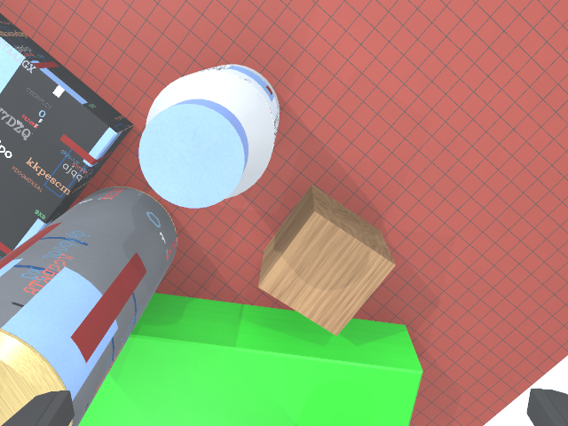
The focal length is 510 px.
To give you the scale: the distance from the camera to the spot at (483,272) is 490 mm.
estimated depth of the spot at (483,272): 490 mm.
